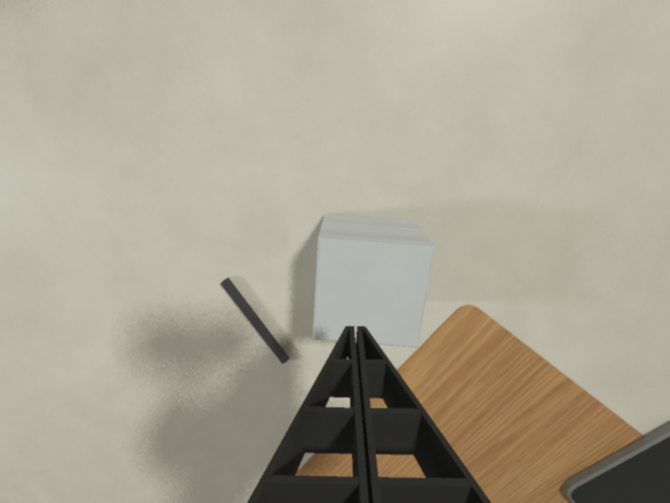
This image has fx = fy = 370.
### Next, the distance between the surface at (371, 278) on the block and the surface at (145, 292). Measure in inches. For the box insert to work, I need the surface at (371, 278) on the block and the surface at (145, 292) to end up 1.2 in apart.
Measured in 3D, the distance from the surface at (371, 278) on the block to the surface at (145, 292) is 6.3 in.

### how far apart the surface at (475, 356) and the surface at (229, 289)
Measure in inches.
Measured in 3D, the distance from the surface at (475, 356) to the surface at (229, 289) is 6.8 in.

